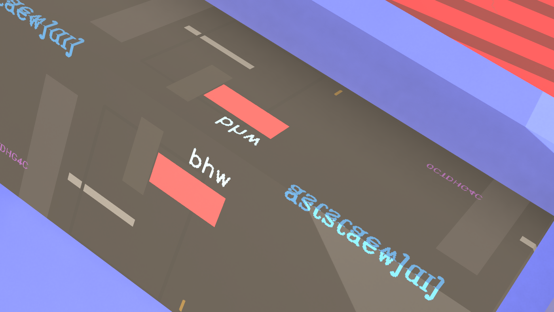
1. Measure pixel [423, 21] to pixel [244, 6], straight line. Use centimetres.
7.9 centimeters or so.
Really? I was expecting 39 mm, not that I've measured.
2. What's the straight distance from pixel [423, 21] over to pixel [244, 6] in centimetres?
Just about 7.9 centimeters.
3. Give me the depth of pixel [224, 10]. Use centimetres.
39.2 centimeters.
